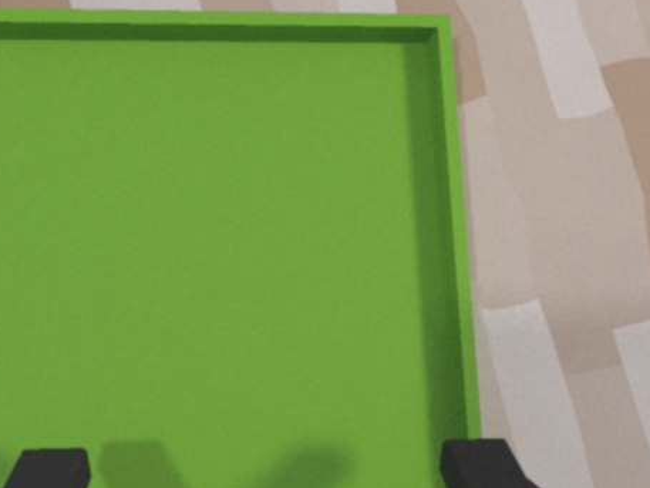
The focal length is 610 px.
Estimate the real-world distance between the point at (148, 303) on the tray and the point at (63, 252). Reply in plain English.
Just about 2cm.
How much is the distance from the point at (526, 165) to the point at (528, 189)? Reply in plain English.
approx 0.6cm
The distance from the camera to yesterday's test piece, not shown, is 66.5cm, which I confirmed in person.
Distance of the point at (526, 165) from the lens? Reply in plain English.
I'd estimate 14.6cm.
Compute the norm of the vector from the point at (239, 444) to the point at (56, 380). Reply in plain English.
Just about 3.9cm.
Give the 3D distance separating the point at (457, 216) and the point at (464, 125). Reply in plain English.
Around 2.7cm, point to point.
